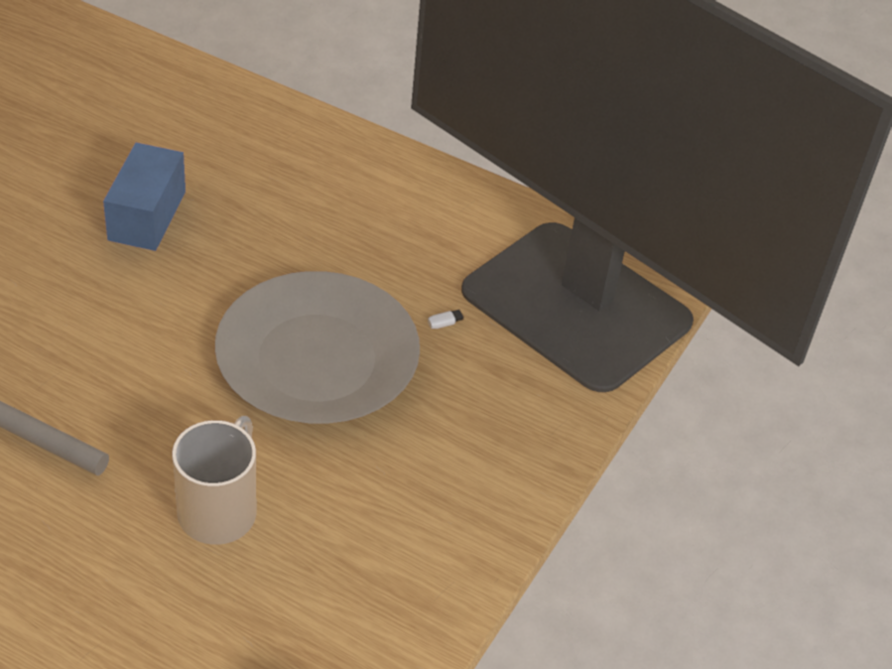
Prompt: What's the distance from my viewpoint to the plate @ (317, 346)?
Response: I'd say 1.76 m.

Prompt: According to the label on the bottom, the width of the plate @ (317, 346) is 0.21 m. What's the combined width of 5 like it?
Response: Going by the figure you gave, it's 1.05 m.

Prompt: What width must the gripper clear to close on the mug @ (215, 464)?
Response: 0.07 m wide.

